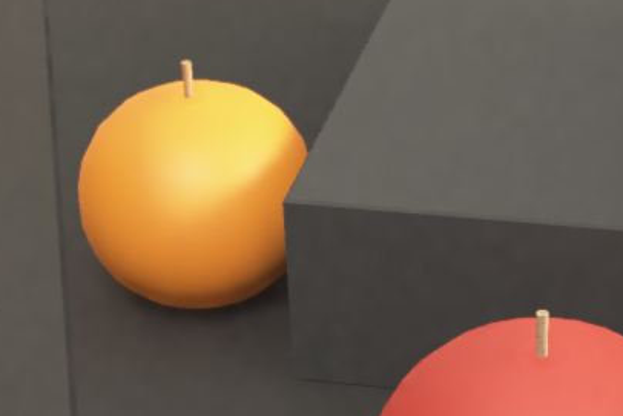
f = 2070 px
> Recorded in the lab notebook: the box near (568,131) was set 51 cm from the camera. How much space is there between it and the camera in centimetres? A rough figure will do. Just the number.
51
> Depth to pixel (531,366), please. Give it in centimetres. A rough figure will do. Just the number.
40
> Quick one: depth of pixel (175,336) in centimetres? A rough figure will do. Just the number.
53
